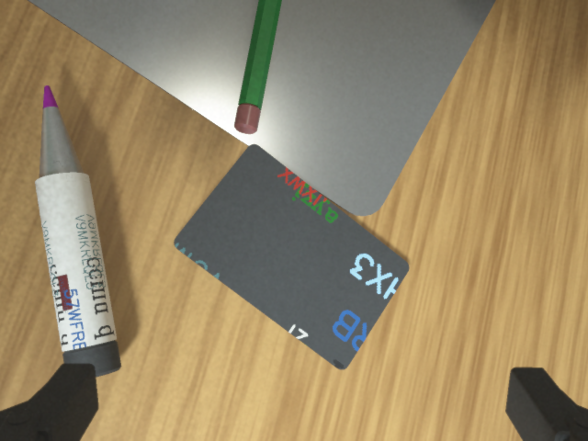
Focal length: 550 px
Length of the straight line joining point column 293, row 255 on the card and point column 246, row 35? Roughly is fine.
10 centimeters

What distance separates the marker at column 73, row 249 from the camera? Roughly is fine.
19 centimeters

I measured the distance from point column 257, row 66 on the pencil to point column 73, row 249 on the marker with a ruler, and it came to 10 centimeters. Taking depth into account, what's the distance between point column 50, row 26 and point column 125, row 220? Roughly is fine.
8 centimeters

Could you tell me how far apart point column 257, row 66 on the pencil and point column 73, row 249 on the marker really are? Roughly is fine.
10 centimeters

